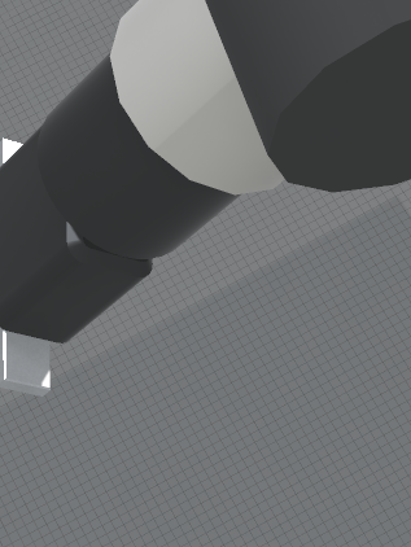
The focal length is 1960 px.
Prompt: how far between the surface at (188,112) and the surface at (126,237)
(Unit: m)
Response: 0.061 m

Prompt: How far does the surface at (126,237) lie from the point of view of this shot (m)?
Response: 0.546 m

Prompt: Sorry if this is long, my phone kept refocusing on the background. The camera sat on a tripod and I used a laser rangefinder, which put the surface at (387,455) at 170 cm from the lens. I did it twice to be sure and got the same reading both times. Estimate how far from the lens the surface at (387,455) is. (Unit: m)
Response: 1.7 m

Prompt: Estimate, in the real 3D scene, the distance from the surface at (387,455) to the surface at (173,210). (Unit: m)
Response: 1.197 m

